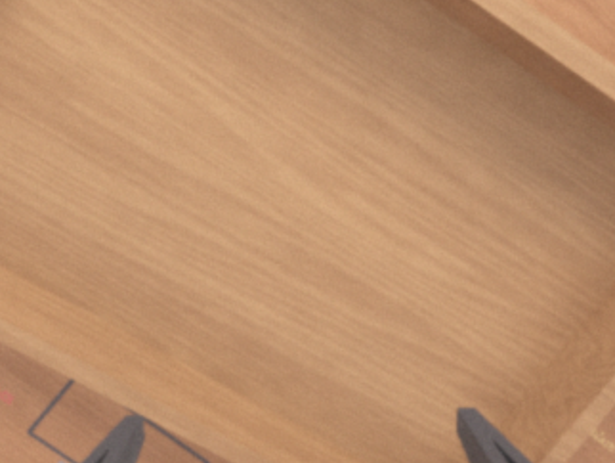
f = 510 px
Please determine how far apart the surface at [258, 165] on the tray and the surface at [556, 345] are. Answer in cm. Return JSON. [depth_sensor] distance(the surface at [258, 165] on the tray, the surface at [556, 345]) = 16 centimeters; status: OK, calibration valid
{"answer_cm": 16}
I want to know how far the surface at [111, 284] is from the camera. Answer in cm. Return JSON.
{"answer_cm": 22.6}
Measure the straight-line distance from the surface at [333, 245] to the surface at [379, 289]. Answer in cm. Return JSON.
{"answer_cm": 2.9}
